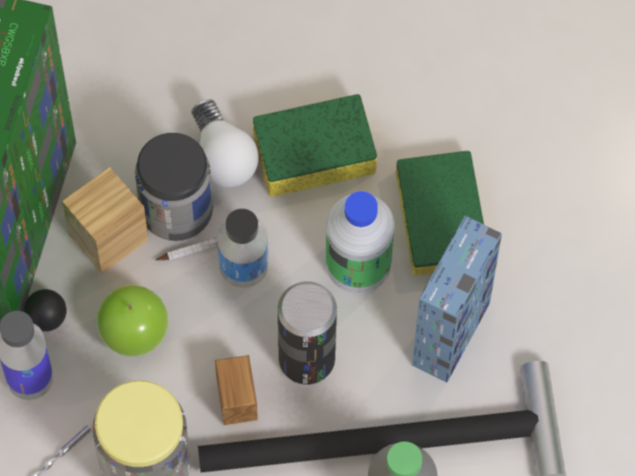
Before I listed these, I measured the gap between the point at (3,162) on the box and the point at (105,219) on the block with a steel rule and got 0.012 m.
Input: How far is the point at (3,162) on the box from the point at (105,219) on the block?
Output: About 0.21 m, going by the photo. Is 0.012 m a typo?
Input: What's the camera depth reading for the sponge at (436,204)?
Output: approx. 2.64 m
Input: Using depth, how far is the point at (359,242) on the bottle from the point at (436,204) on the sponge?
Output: approx. 0.13 m
